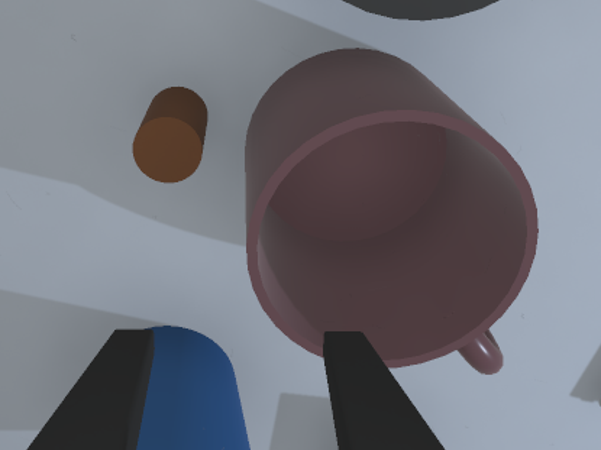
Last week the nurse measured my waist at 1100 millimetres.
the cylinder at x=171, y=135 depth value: 210 millimetres
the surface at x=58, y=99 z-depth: 241 millimetres
